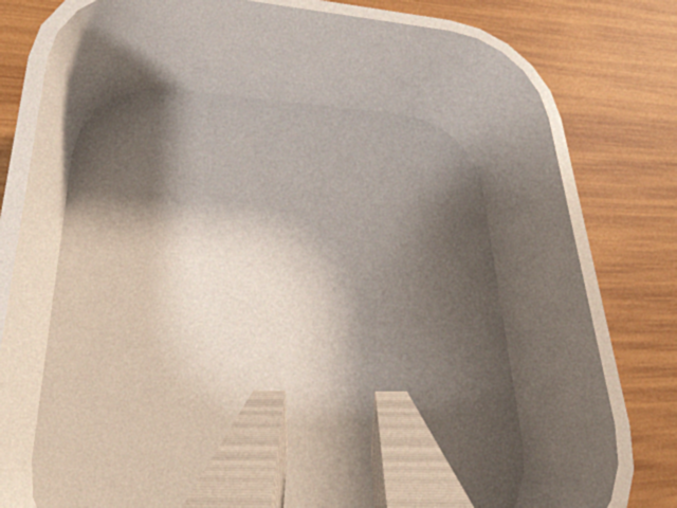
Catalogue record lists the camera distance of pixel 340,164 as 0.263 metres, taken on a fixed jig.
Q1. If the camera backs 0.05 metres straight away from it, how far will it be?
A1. 0.313 metres

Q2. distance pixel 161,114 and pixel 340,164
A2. 0.076 metres

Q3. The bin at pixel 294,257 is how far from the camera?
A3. 0.241 metres

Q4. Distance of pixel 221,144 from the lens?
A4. 0.252 metres

